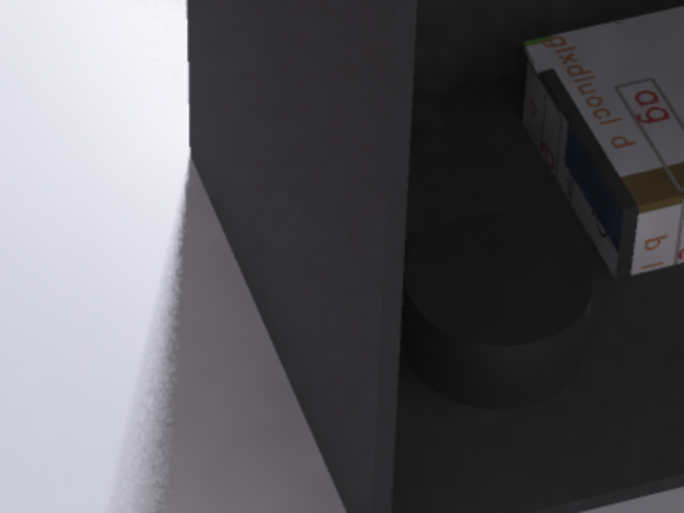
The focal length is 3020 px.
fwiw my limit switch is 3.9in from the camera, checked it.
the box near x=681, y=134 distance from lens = 34in.
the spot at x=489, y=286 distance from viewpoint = 32.3in.
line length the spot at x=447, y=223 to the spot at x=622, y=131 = 2.5in.
